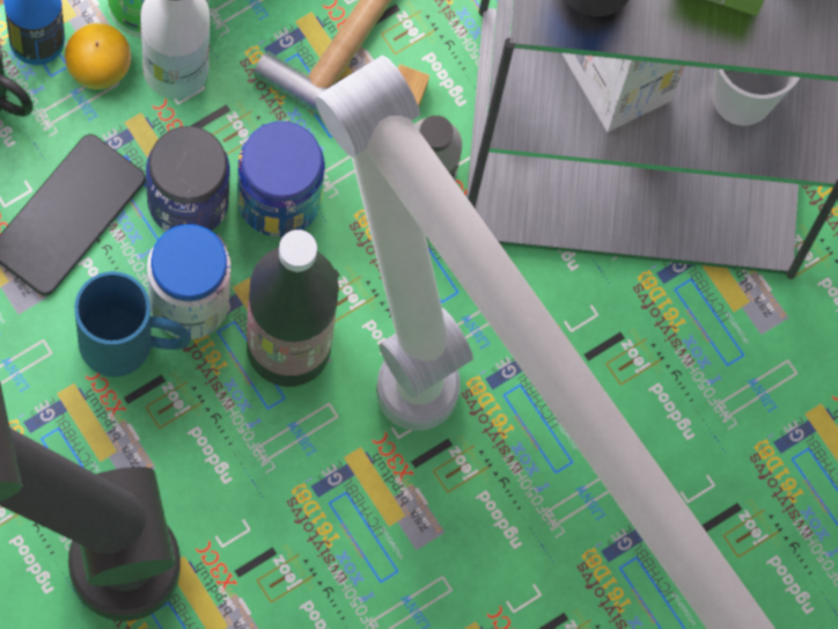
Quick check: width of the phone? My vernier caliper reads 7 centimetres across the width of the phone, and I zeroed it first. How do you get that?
True size ≈ 7.0 cm (from the question)
There's nothing to calculate: the width is 7.0 cm.
